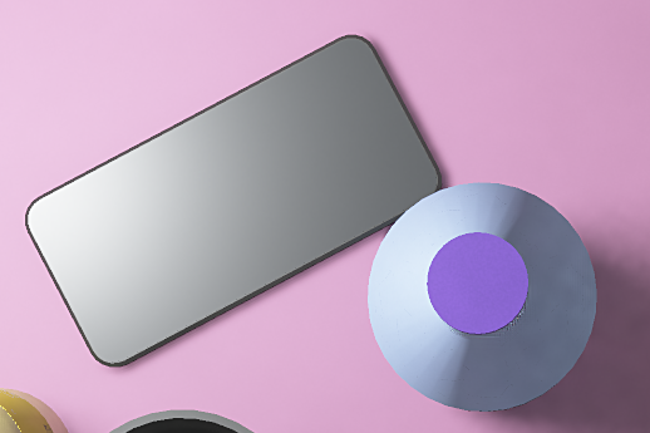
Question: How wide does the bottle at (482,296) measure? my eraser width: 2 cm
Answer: Around 7.5 cm

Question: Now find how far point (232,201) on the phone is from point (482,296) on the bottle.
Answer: Around 31.3 cm

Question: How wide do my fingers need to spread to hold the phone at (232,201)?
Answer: Around 7.4 cm

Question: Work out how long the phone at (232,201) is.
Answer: Around 15.2 cm

